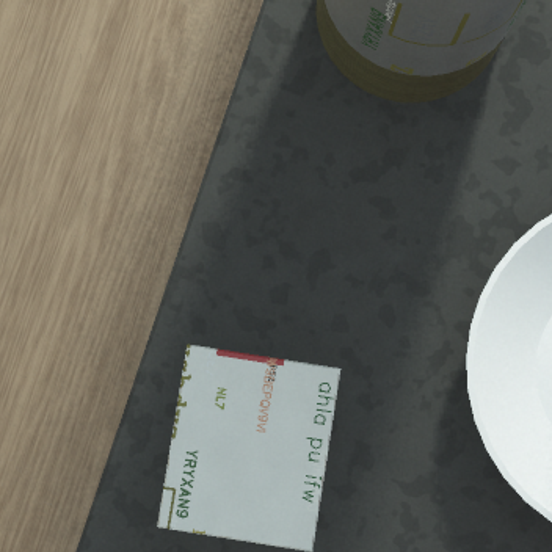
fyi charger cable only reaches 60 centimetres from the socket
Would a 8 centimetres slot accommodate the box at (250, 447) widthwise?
yes
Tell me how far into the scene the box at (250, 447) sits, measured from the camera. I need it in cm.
The distance from the camera to the box at (250, 447) is 53 centimetres.
